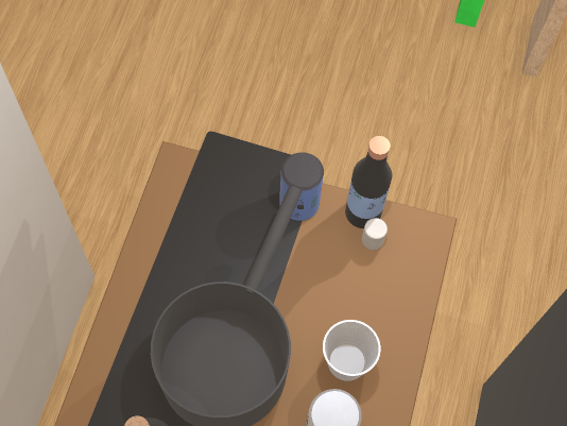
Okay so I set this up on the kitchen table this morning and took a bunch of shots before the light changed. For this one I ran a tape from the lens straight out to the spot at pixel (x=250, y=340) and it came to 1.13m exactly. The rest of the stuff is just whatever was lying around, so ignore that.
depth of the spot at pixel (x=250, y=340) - 1.13m
